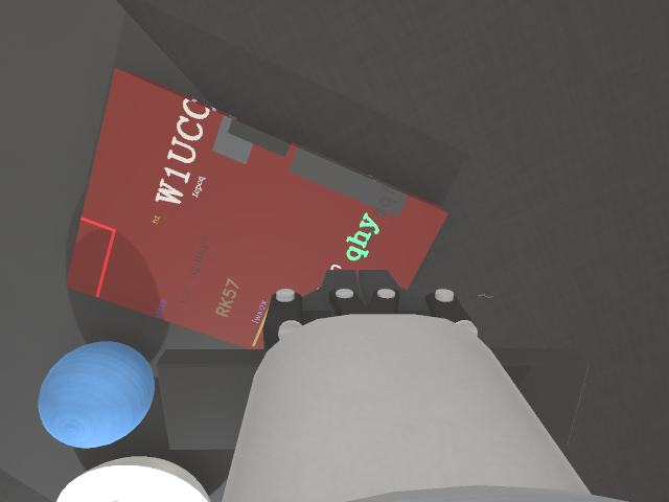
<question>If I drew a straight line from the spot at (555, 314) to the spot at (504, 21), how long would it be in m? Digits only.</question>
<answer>0.173</answer>
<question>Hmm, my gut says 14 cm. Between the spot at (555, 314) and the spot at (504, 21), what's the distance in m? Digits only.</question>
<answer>0.173</answer>
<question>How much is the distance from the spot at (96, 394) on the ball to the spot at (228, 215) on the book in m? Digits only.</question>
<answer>0.113</answer>
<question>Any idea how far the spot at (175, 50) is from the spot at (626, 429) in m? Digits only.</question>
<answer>0.378</answer>
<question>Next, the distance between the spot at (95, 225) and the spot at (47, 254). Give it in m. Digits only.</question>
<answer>0.046</answer>
